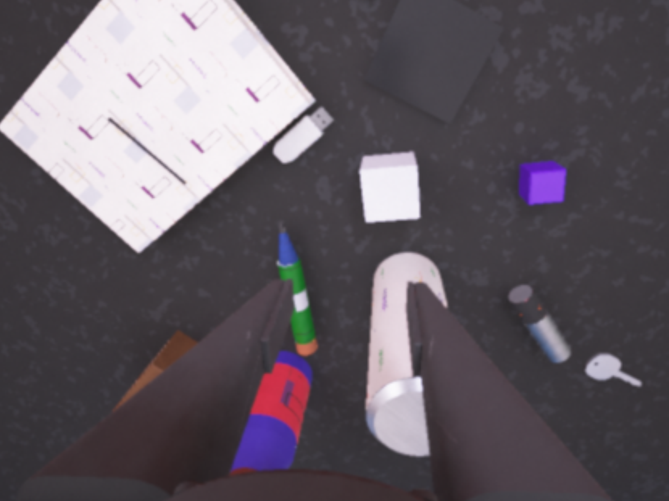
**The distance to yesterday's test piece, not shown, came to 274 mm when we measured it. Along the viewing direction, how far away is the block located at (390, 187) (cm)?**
23.9

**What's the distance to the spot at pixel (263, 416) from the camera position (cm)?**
30.3

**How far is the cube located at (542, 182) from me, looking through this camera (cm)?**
23.6

